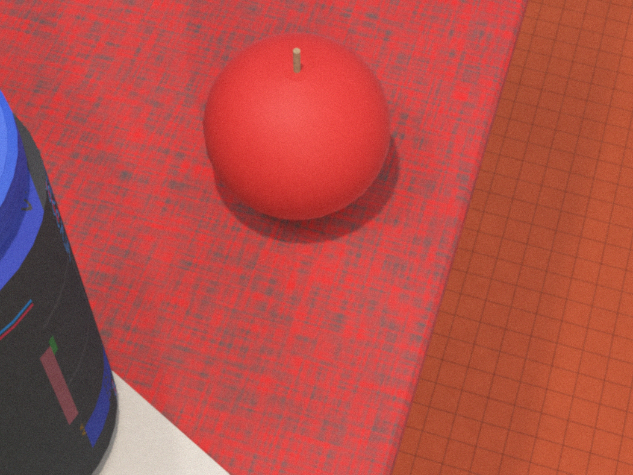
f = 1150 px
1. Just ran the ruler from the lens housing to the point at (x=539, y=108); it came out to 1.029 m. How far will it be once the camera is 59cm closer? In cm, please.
43.9cm
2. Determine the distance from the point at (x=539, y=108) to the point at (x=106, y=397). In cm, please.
Around 78.4cm
